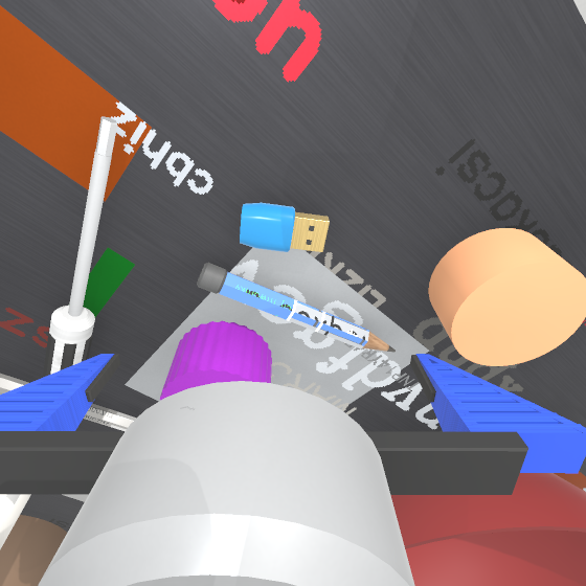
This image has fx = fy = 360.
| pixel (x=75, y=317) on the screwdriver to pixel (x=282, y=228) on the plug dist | 3 inches |
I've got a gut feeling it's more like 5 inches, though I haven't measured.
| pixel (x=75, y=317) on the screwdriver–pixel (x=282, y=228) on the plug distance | 3 inches |
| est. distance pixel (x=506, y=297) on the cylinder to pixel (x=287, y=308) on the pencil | 3 inches |
